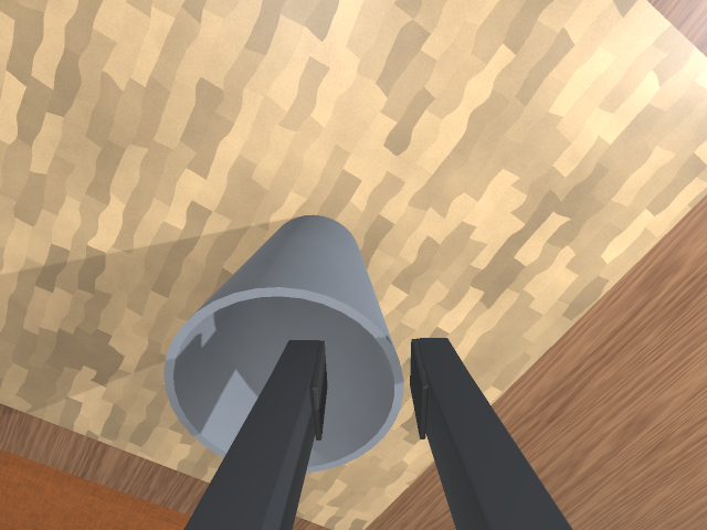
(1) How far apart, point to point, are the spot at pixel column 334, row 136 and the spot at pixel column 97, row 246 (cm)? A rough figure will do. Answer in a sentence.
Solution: Measured in 3D, the distance from the spot at pixel column 334, row 136 to the spot at pixel column 97, row 246 is 15 centimeters.
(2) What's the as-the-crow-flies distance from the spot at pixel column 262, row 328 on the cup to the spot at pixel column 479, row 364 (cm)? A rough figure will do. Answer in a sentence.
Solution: Measured in 3D, the distance from the spot at pixel column 262, row 328 on the cup to the spot at pixel column 479, row 364 is 15 centimeters.
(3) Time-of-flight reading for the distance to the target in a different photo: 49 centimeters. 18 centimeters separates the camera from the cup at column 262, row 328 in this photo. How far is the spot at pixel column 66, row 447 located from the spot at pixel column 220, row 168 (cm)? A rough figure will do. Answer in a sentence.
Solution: The distance from the spot at pixel column 66, row 447 to the spot at pixel column 220, row 168 is 24 centimeters.
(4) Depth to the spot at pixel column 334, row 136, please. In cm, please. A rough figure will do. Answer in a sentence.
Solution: The scene depth at the spot at pixel column 334, row 136 is 19 centimeters.
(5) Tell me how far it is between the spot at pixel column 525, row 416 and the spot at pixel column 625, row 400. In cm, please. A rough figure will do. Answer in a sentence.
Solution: The spot at pixel column 525, row 416 and the spot at pixel column 625, row 400 are 7 centimeters apart.
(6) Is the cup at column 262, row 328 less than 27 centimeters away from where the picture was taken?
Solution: Yes.
